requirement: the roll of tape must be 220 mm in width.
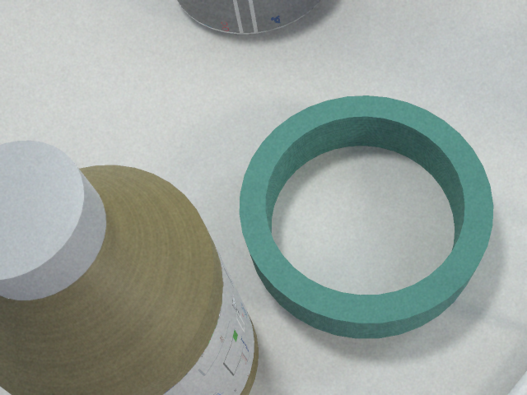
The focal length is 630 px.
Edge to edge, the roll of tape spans 96 mm.
